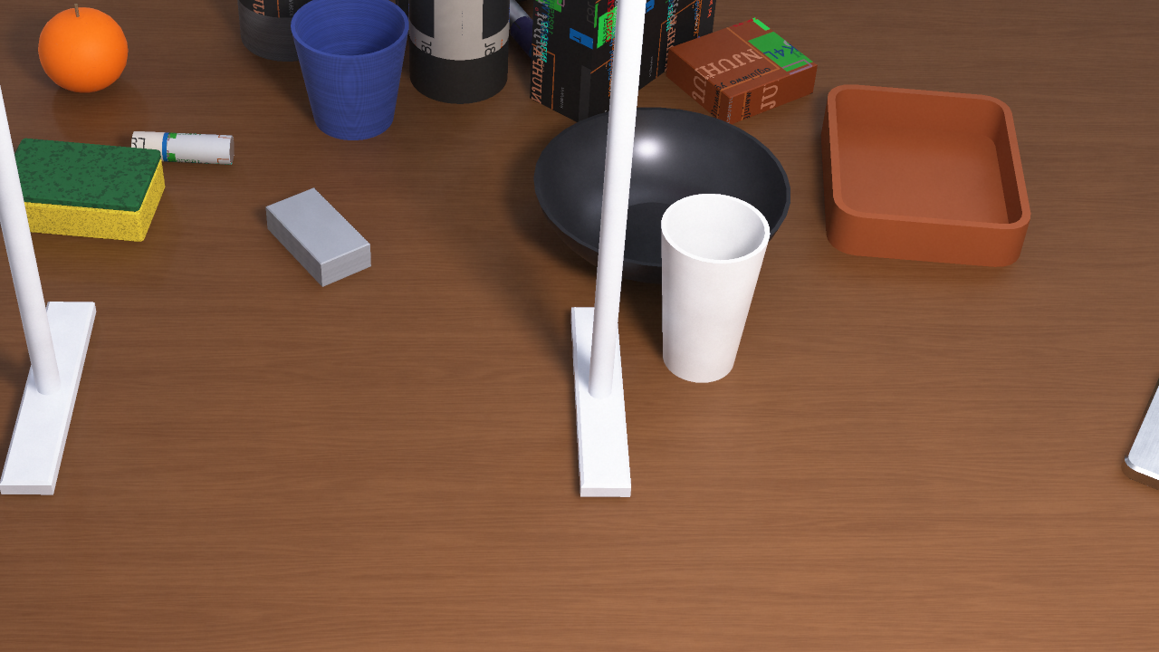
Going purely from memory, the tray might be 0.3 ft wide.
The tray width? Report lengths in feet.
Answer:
0.5
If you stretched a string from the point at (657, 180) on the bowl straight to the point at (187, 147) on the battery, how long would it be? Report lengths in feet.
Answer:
1.1
